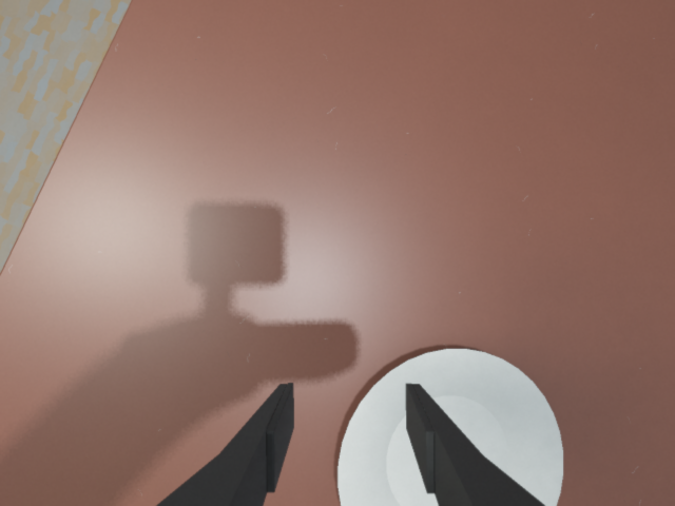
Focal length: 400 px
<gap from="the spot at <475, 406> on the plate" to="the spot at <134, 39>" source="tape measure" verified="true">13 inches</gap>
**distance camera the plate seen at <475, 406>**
The camera is 10.7 inches from the plate seen at <475, 406>.

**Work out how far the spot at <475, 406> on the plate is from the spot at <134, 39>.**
13 inches, going by the figure you gave.

